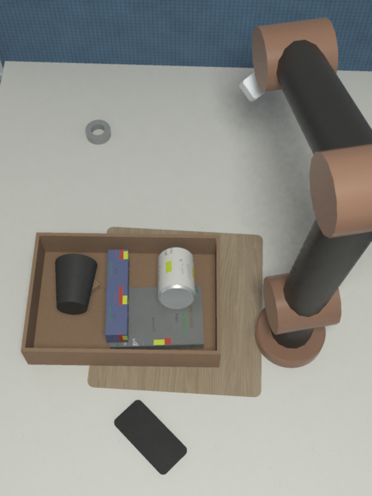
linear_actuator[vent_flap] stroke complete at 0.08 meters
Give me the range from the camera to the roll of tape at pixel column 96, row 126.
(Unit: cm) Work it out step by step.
Real span ≈ 5.9 cm
Edges: (85, 134), (110, 130)
Span in the image = √((110 − 85)² + (134 − 130)²) = 25 px
Focal length ≈ 720 px
Depth = focal length × real span ÷ span in the image = 720 × 5.9 ÷ 25 = 169.9 cm
